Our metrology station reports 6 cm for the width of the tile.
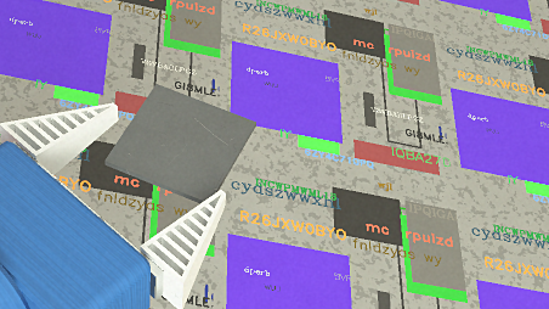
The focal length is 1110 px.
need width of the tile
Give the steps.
True span ~ 6.0 cm, as given
No estimate is needed, so the answer is 6.0 cm.
